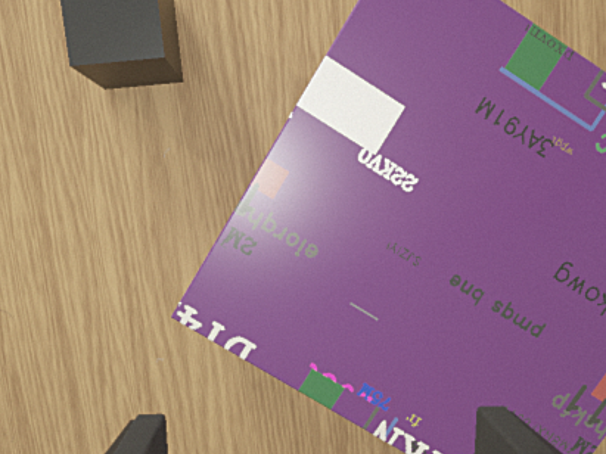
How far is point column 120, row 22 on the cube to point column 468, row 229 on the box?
170 mm.
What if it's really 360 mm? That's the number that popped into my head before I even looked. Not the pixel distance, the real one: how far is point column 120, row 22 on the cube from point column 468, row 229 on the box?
170 mm.
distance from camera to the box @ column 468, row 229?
196 mm.
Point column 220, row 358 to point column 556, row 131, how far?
193 mm.
